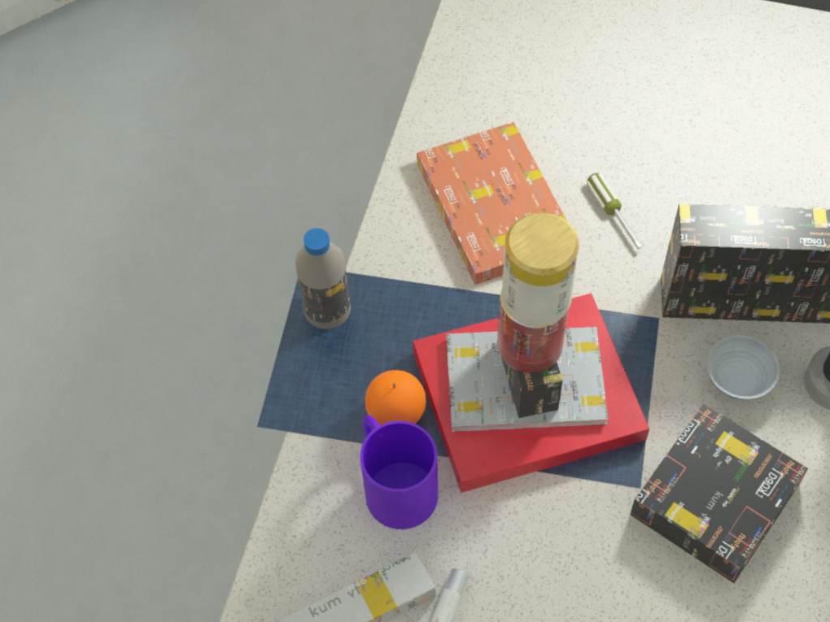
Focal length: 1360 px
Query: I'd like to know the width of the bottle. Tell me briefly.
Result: 0.2 ft or so.
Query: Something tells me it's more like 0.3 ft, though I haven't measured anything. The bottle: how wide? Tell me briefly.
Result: Maybe 0.2 ft.
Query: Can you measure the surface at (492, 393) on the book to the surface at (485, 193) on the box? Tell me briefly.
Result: roughly 1 ft
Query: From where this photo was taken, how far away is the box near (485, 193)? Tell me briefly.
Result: I'd estimate 5.8 ft.
